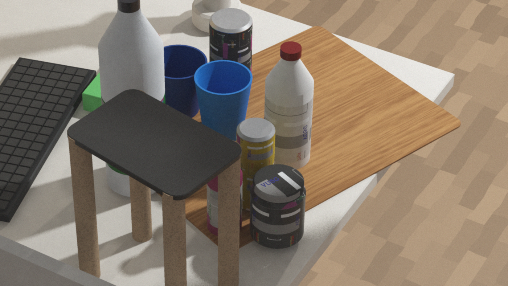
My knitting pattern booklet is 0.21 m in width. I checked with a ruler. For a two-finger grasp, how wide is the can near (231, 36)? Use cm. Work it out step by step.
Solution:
Depth ~ 213.8 cm
Opposite edges: (209, 40), (252, 40)
Span in pixels = 252 - 209 = 43 px
Focal length ~ 1400 px
True span = depth * span in pixels / focal length = 213.8 * 43 / 1400 = 6.6 cm
